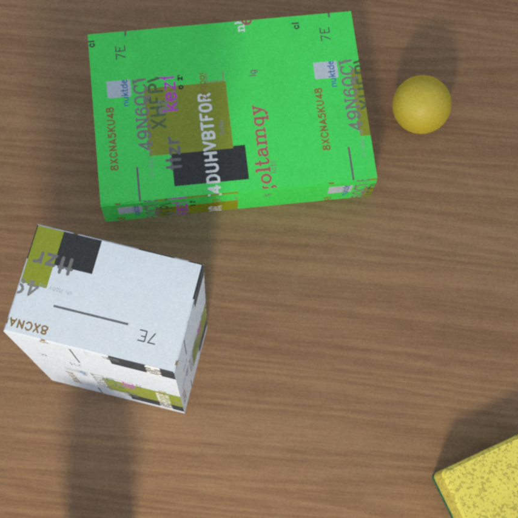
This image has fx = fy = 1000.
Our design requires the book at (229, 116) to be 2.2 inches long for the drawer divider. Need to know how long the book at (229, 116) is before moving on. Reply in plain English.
That's around 7.7 inches.

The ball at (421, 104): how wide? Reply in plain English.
Roughly 1.6 inches.

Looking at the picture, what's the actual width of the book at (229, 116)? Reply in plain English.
I'd put it at 5.4 inches.

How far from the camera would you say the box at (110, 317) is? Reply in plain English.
21.2 inches from the camera.

